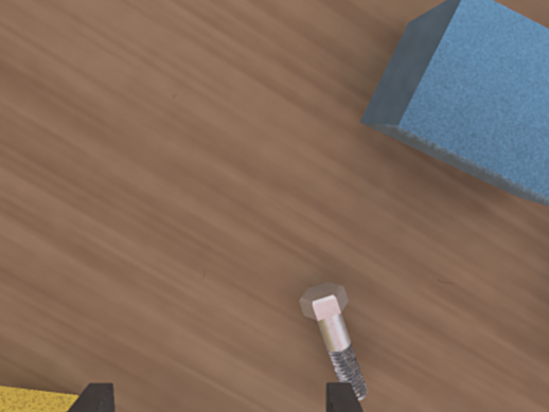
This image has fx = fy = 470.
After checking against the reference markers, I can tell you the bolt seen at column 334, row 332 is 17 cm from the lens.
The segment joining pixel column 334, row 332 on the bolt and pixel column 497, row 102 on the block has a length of 9 cm.
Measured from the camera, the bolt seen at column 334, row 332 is 17 cm away.
